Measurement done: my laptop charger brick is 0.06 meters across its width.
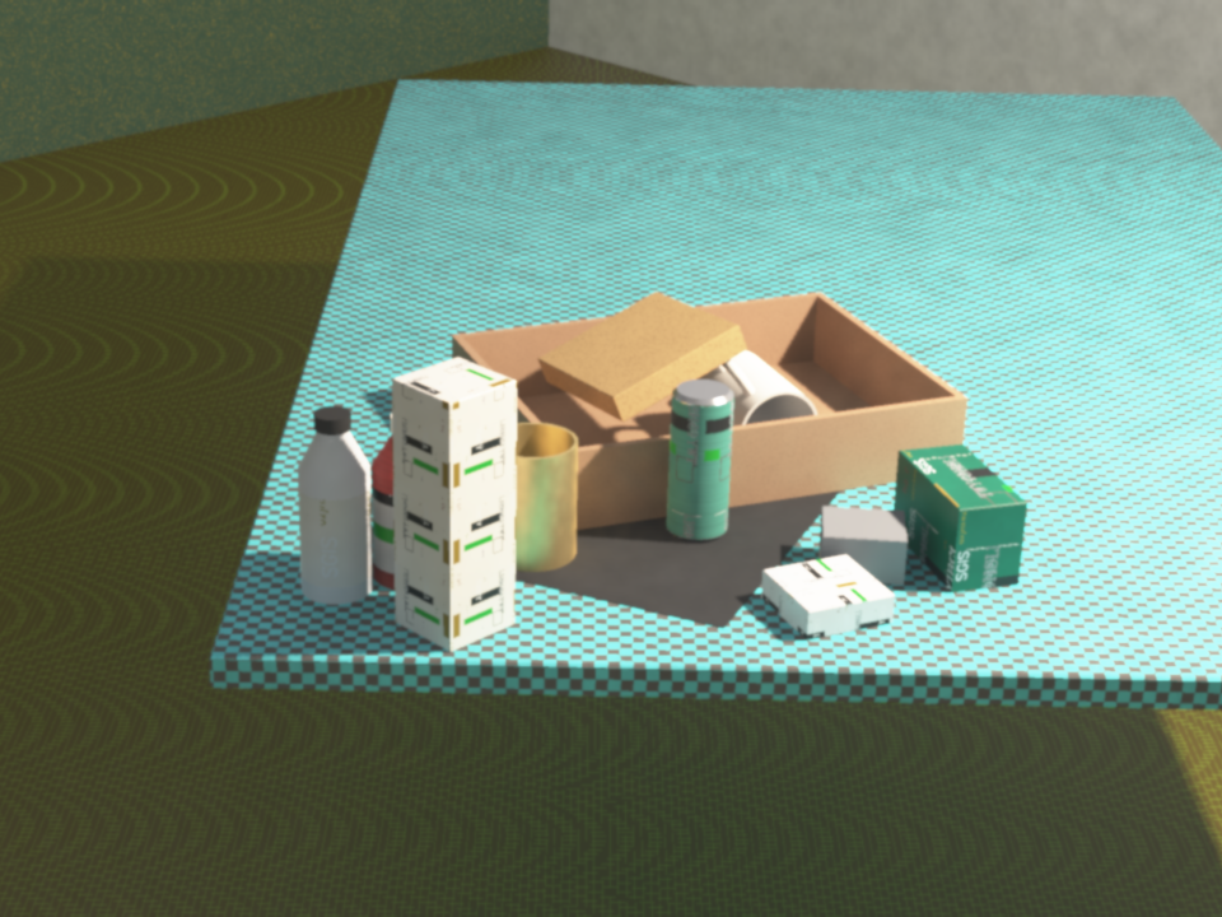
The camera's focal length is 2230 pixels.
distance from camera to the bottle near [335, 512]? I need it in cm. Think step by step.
Physical size: about 5.6 cm
Edges: (299, 506), (369, 504)
Size in the image = sqrt((369 - 299)^2 + (506 - 504)^2) = 70 px
Distance from the camera = focal length * physical size / size in the image = 2230 * 5.6 / 70 = 178.4 cm
